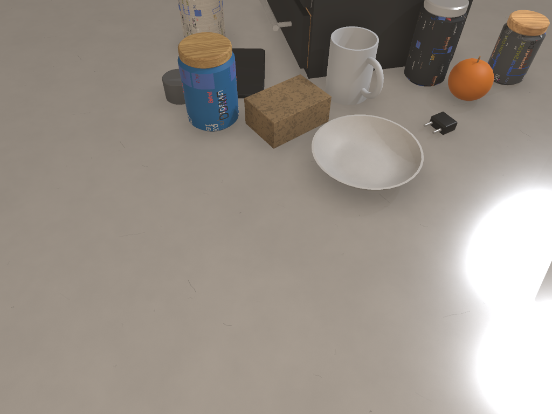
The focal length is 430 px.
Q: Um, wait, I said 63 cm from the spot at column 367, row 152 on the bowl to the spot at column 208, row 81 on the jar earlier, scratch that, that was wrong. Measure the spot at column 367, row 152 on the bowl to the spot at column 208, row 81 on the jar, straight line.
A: roughly 24.3 cm
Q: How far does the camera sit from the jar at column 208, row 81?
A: roughly 57.7 cm
